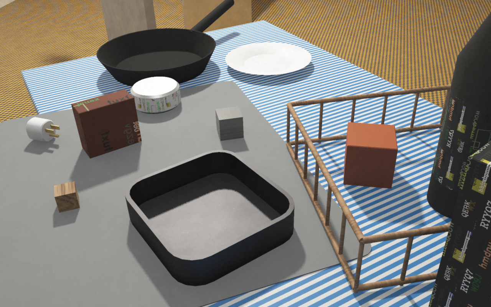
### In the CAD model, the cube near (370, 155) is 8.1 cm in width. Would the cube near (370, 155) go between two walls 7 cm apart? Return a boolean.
false

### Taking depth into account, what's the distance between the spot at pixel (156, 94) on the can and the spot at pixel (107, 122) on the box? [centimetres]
16.5

